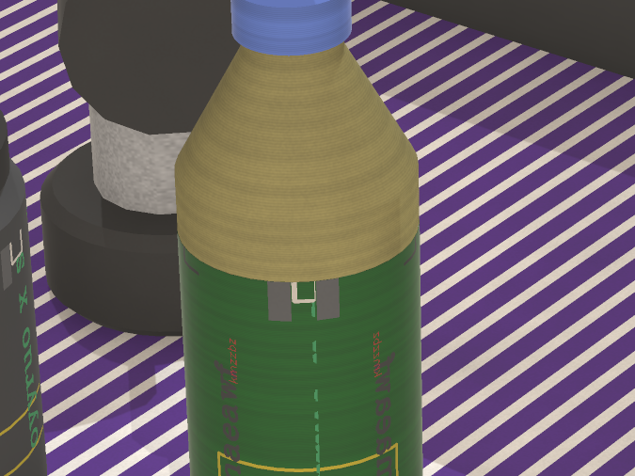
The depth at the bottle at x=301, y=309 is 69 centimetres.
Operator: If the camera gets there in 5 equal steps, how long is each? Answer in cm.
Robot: 13.8
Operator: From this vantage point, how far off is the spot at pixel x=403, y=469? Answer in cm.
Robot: 72.3
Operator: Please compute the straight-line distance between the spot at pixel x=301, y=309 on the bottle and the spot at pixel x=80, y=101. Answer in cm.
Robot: 27.4
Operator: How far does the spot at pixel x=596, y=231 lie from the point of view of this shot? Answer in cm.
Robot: 87.5
